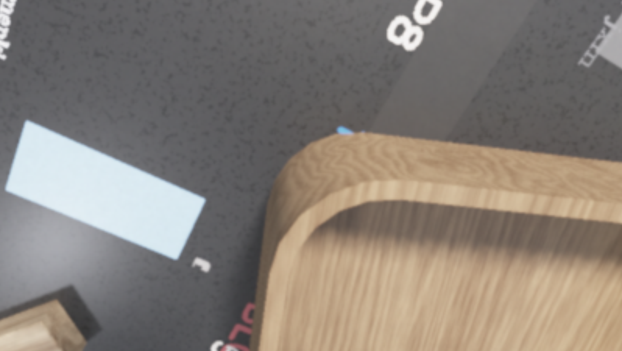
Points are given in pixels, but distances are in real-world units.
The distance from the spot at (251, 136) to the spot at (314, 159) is 0.036 m.
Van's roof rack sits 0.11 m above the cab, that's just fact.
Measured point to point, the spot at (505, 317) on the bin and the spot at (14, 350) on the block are 0.262 m apart.
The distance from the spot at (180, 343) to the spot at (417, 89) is 0.184 m.
